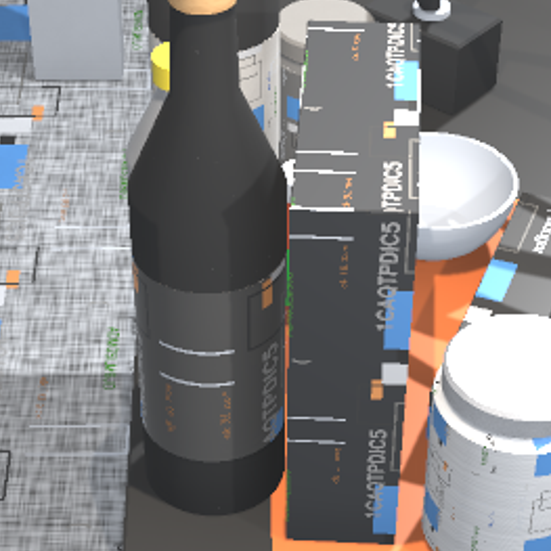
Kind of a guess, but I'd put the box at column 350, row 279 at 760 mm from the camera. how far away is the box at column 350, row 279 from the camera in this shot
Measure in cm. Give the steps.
True span ≈ 5.6 cm
Edges: (290, 281), (414, 283)
Span in pixels = √((414 − 290)² + (283 − 281)²) = 124 px
Focal length ≈ 1750 px
Depth = focal length × true span / span in pixels = 1750 × 5.6 / 124 = 79.0 cm
